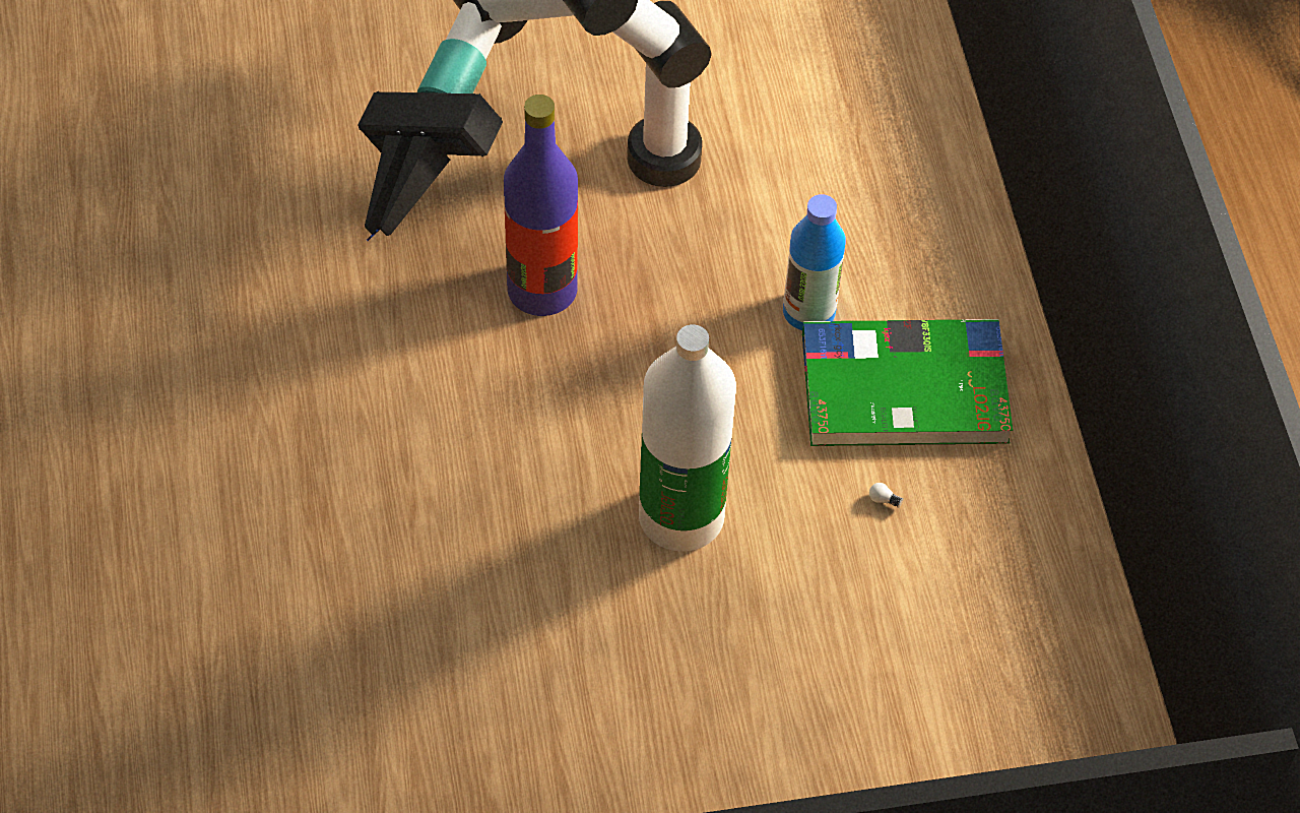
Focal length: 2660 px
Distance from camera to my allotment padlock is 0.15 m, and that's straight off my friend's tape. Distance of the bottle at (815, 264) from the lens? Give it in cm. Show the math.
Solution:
Physical size ≈ 5.5 cm
Endpoints: (789, 259), (841, 265)
Size in the image = sqrt((841 - 789)^2 + (265 - 259)^2) = 52 px
Depth = focal length * physical size / size in the image = 2660 * 5.5 / 52 = 281.3 cm
